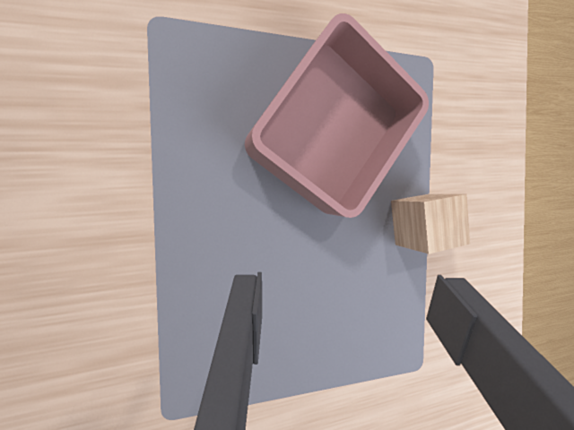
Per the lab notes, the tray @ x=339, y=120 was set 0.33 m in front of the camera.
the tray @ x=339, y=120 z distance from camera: 0.33 m
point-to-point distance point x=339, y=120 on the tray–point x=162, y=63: 0.189 m
